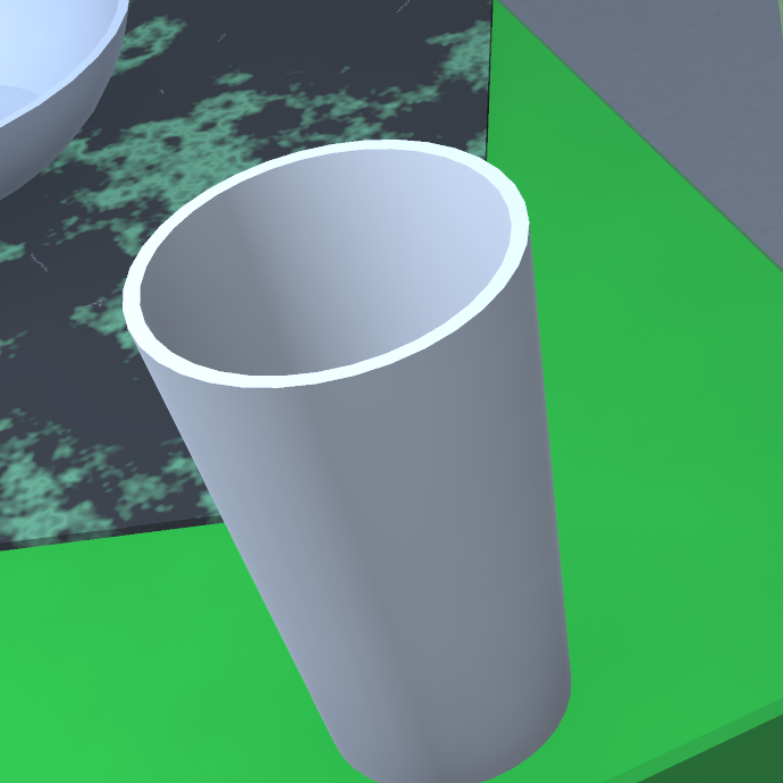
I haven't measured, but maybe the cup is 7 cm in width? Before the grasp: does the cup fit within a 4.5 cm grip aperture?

No.

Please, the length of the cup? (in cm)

12.1 cm.

